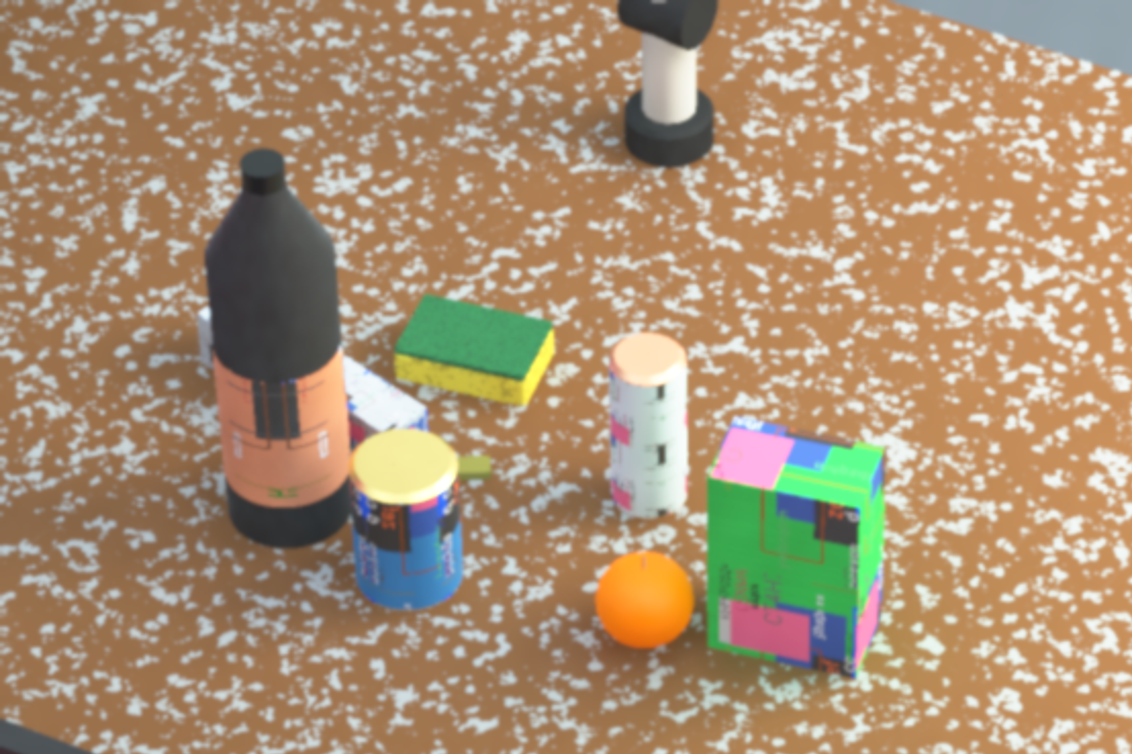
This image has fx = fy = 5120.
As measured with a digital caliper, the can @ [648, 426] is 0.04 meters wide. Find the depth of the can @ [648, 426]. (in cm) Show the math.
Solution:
Physical size = 4.0 cm (from the question)
Endpoints: (609, 426), (685, 426)
Apparent size = 685 - 609 = 76 px
Distance from the camera = focal length * physical size / apparent size = 5120 * 4.0 / 76 = 269.5 cm
